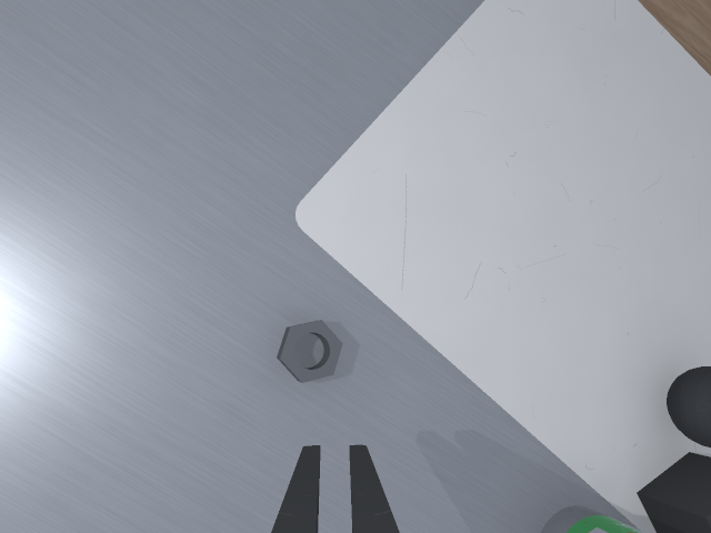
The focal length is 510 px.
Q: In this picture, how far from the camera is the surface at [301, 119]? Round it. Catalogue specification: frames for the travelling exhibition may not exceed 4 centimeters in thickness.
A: 26 centimeters or so.
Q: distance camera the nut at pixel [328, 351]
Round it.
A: 23 centimeters from the camera.
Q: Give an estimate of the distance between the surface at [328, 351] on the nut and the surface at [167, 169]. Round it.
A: I get 11 centimeters.
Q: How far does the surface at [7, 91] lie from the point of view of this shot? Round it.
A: Roughly 22 centimeters from the viewpoint.
